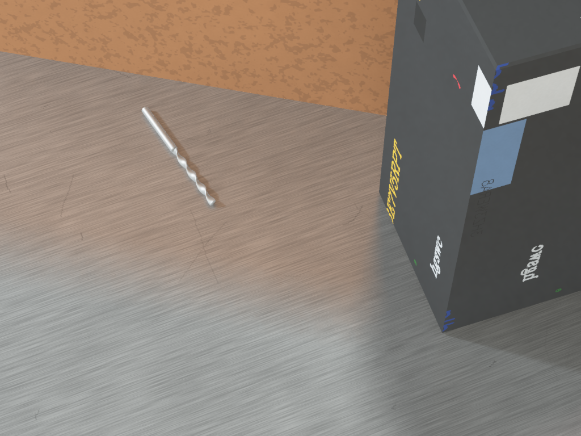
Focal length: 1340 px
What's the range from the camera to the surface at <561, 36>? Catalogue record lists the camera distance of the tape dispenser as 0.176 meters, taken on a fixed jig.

approximately 0.366 meters

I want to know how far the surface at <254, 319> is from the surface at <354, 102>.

approximately 0.104 meters

